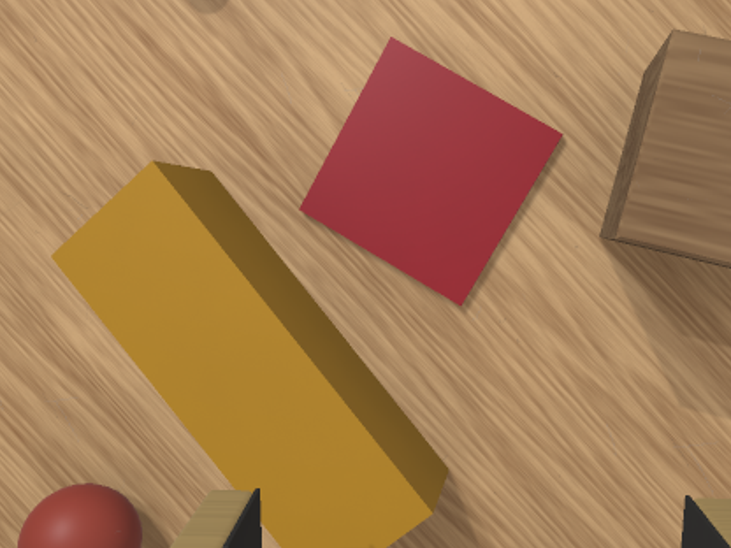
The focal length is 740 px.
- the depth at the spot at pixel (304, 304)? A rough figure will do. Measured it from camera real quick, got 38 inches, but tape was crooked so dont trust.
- 10 inches
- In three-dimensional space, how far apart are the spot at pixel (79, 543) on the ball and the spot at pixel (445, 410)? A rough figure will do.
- 5 inches
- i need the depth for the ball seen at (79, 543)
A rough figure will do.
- 10 inches
